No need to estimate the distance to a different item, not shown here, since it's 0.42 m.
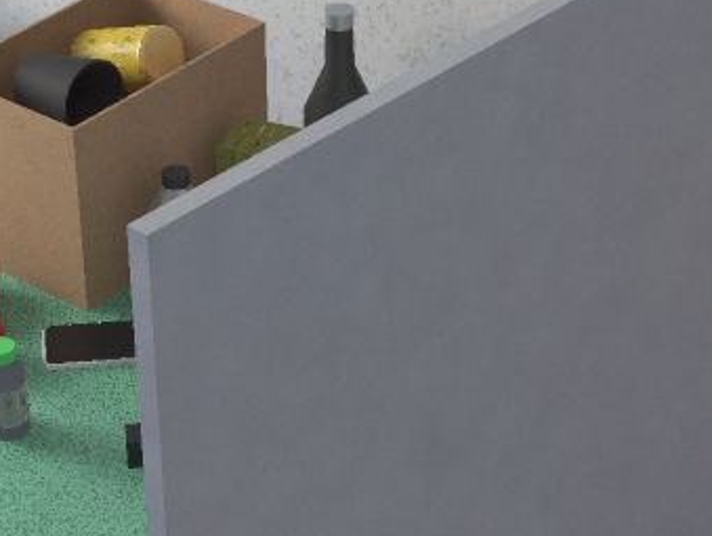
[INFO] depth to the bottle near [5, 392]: 2.26 m.
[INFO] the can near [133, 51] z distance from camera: 2.51 m.
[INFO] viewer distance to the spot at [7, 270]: 2.54 m.
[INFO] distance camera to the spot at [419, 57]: 2.81 m.
